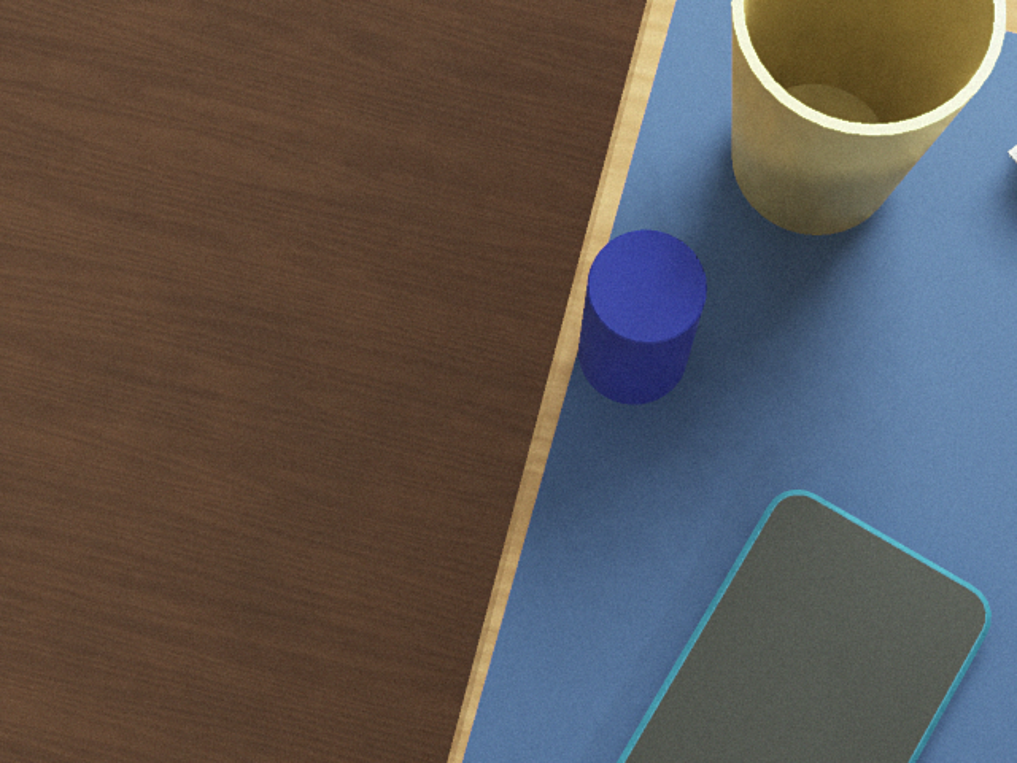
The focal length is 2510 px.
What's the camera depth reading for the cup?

It's 78.3 cm away.

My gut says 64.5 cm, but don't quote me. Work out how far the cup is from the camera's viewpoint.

About 78.3 cm from the camera.

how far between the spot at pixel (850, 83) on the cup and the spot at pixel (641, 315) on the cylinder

About 13 cm apart.

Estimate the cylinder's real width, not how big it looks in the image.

It's about 3.2 cm across.

